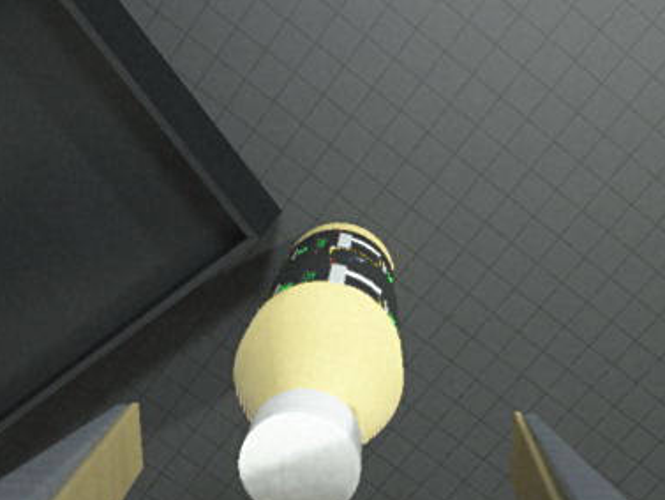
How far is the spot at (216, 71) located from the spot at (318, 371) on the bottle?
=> 18.1 cm.
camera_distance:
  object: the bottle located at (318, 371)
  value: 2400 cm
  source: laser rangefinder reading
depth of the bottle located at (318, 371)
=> Roughly 18.2 cm. The 2400 cm figure must have the wrong number or unit.
